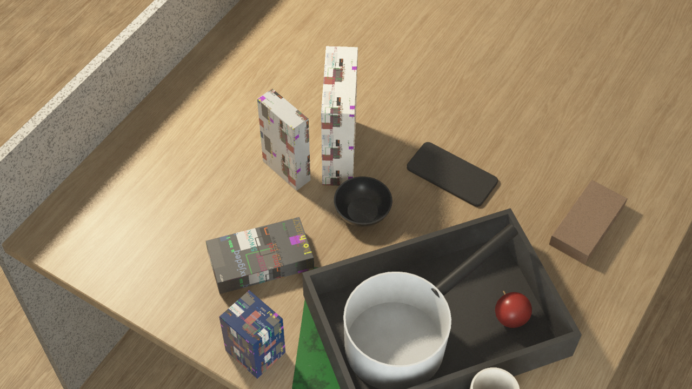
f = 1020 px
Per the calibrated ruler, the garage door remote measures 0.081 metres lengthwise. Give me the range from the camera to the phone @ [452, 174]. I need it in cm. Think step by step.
Real size ≈ 15.9 cm
Edges: (415, 153), (489, 193)
Apparent size = √((489 − 415)² + (193 − 153)²) = 84 px
Depth = focal length × real size ÷ apparent size = 1020 × 15.9 ÷ 84 = 193.1 cm
